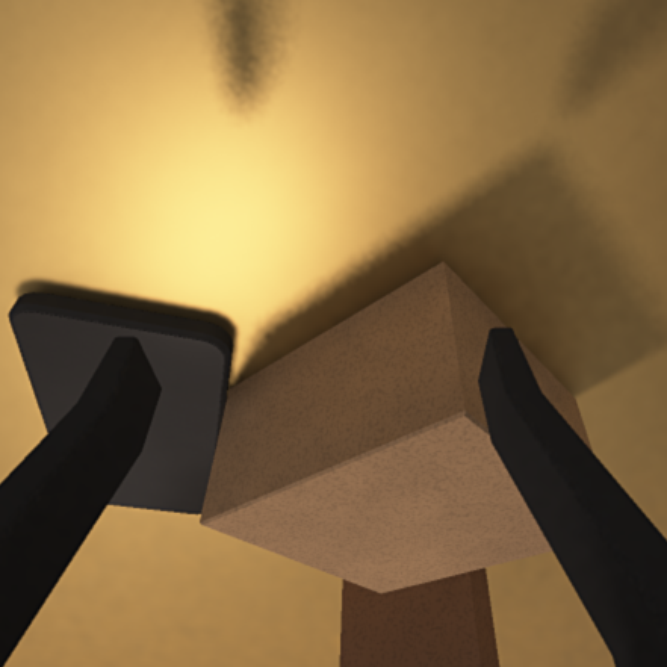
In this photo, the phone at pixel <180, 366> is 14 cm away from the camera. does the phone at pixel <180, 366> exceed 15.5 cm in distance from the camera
no
